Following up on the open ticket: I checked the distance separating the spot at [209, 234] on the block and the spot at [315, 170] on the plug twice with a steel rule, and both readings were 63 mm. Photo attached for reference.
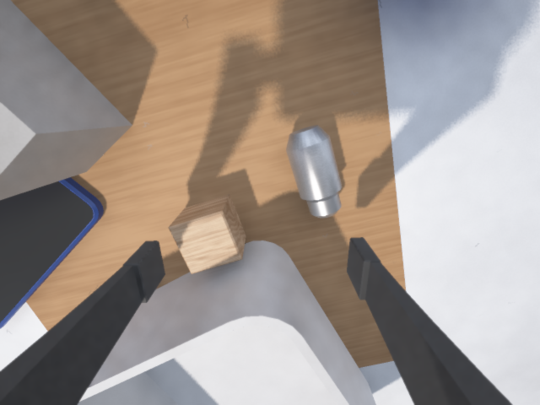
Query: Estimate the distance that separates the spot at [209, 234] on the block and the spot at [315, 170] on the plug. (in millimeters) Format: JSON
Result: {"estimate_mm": 63}
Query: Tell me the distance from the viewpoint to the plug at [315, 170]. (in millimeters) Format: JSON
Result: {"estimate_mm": 126}
